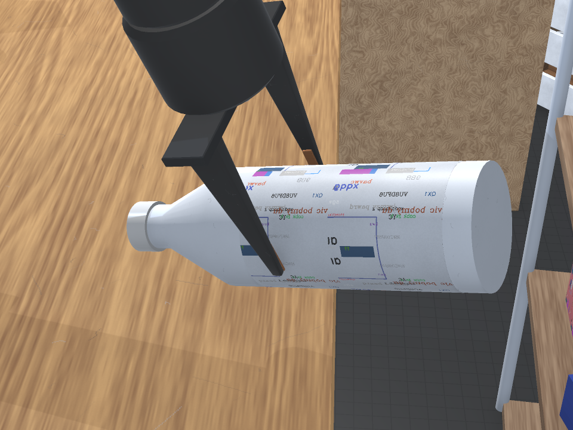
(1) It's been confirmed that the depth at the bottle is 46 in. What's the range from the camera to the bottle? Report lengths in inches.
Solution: 46 in.
